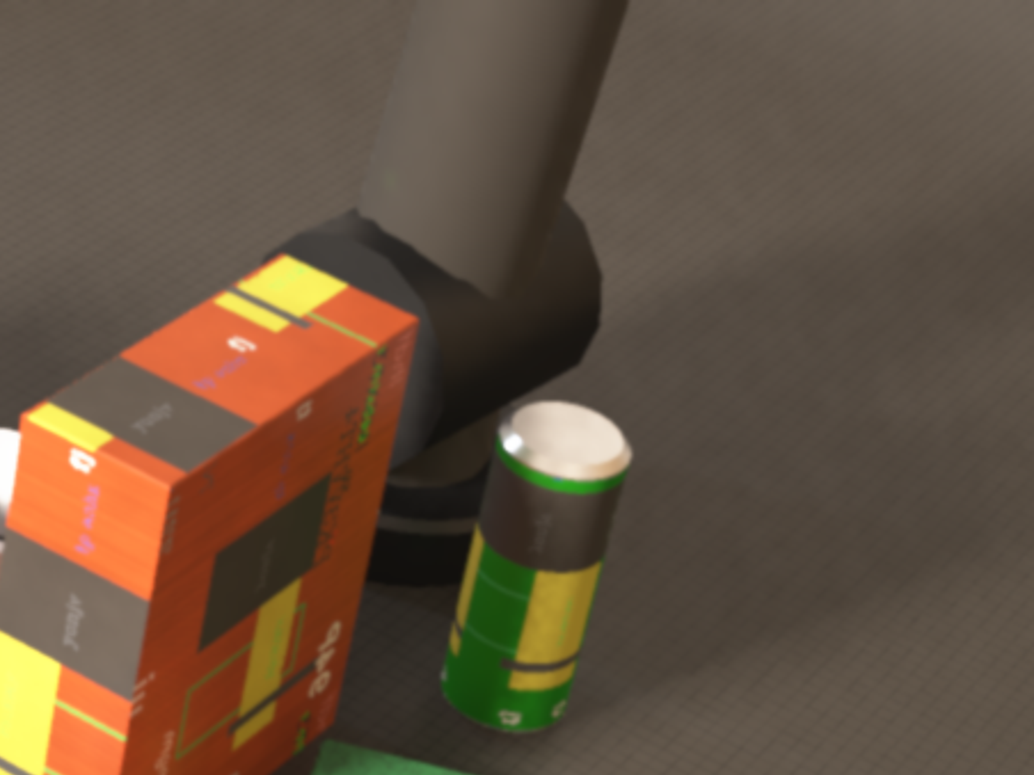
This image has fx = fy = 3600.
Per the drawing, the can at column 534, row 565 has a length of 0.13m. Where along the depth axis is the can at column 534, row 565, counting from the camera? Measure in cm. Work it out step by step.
Real span = 13.0 cm, as given
Edges: (493, 731), (574, 405)
Span in pixels = sqrt((574 - 493)**2 + (731 - 405)**2) = 336 px
Depth = focal length * real span / span in pixels = 3600 * 13.0 / 336 = 139.3 cm
